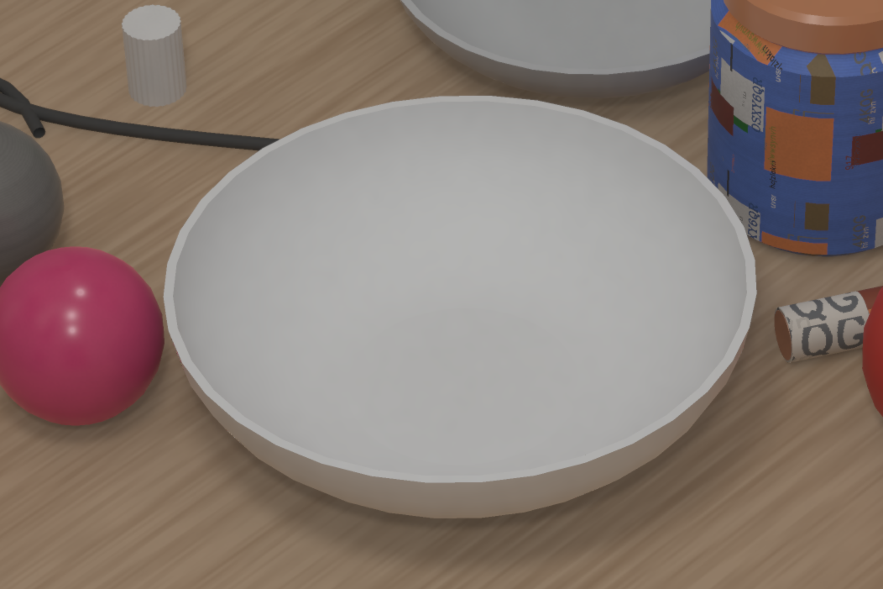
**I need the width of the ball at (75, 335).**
My estimate is 5.6 cm.

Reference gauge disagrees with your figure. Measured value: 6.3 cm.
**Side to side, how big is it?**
That's given as 6.3 cm.

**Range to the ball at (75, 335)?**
That's 135.6 cm.

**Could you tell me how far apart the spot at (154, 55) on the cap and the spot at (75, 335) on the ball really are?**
Straight line: 20 cm.

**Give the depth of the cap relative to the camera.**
That's 152.1 cm.

